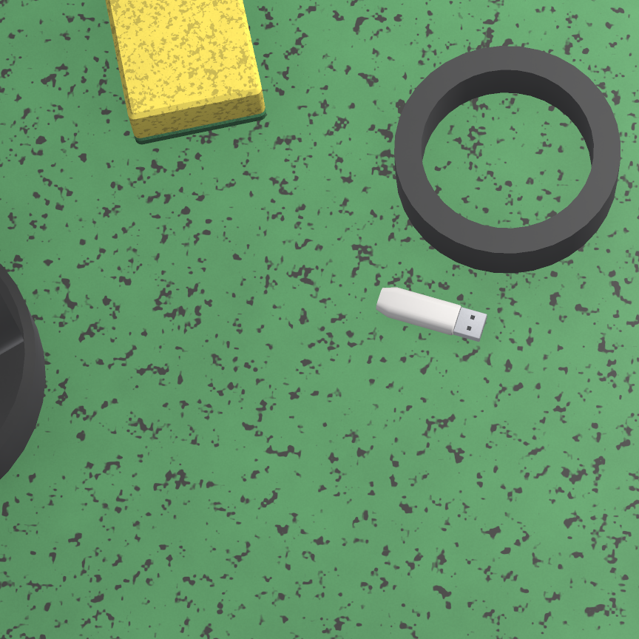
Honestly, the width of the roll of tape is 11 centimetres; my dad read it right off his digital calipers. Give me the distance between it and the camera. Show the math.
Real span ≈ 11.0 cm (as stated)
Opposite edges: (394, 159), (620, 159)
Span in the image = 620 - 394 = 226 px
Focal length ≈ 2570 px
Depth = focal length · real span / span in the image = 2570 · 11.0 / 226 = 125.1 cm
